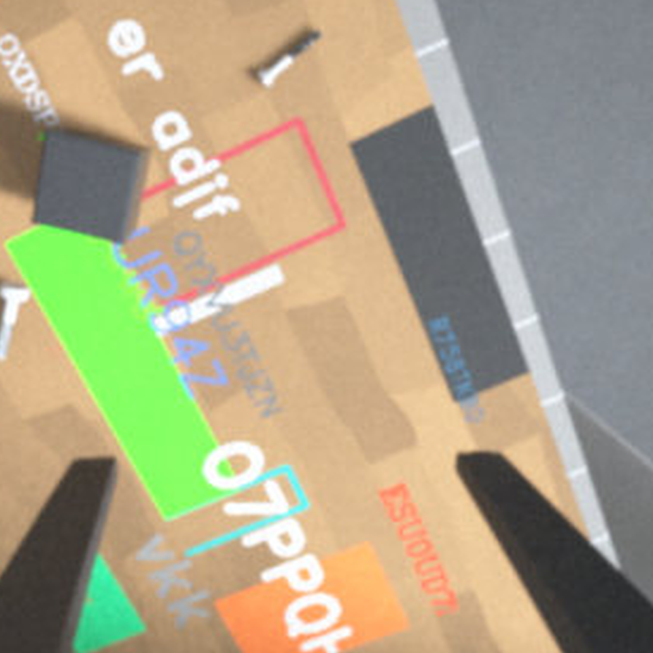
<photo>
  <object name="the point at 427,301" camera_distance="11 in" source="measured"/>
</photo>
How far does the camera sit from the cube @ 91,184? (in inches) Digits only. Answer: 8.1
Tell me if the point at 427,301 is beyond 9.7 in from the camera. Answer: yes
